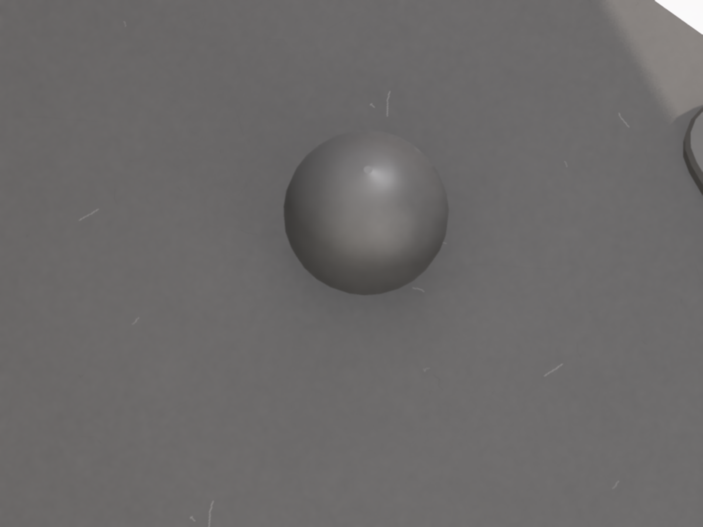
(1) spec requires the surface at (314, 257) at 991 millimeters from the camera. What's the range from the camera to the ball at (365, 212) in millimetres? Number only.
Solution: 798
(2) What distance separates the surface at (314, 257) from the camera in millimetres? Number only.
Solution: 812
